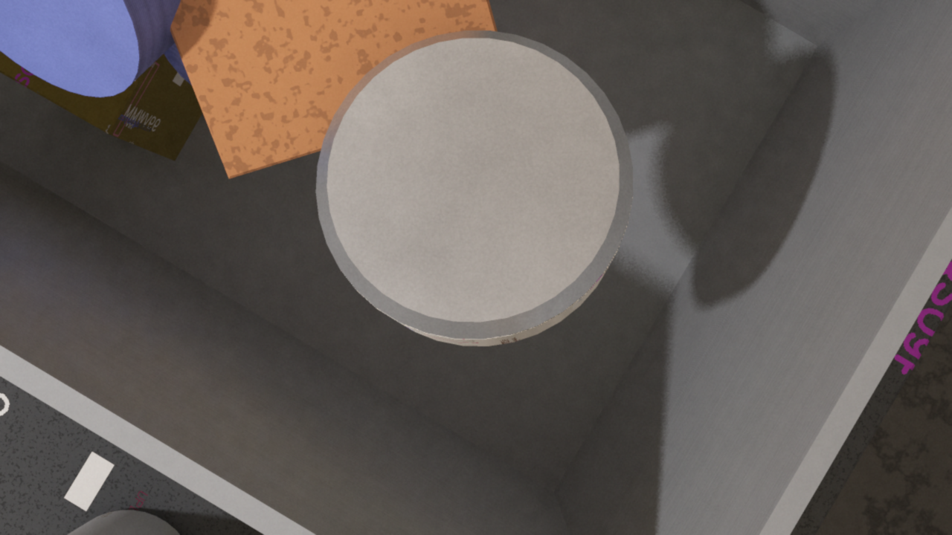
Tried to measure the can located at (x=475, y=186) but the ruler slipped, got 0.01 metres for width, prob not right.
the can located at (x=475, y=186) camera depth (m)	0.223
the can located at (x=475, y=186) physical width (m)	0.084
